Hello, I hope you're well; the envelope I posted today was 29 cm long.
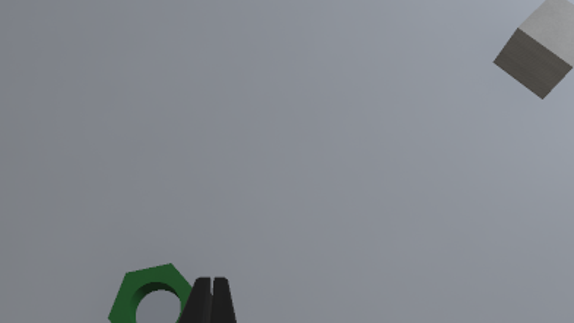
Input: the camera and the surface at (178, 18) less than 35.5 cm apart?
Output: Yes
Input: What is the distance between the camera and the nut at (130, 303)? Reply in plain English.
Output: Measured from the camera, the nut at (130, 303) is 23.4 cm away.
